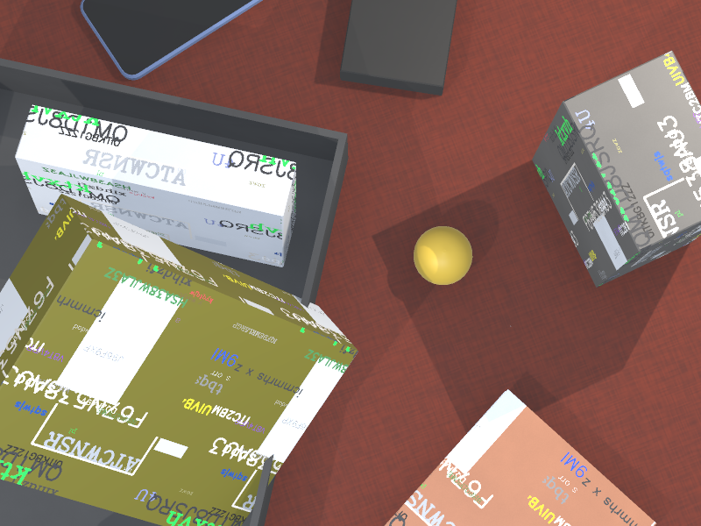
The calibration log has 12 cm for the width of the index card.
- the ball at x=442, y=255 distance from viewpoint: 100.9 cm
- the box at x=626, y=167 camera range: 89.2 cm
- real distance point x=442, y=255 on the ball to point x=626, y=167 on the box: 16.2 cm
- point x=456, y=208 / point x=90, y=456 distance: 31.6 cm
